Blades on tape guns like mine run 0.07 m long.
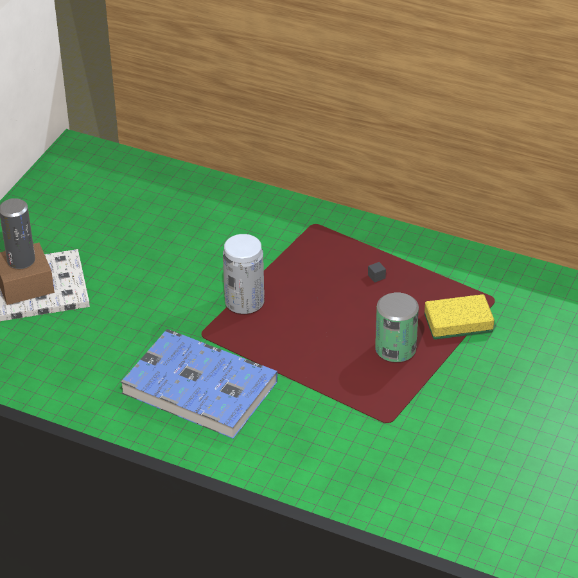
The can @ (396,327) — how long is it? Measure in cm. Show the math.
Depth ~ 297.7 cm
Endpoints: (395, 362), (398, 292)
Apparent span = sqrt((398 - 395)**2 + (362 - 292)**2) = 70 px
Focal length ~ 1660 px
Actual span = depth * apparent span / focal length = 297.7 * 70 / 1660 = 12.6 cm
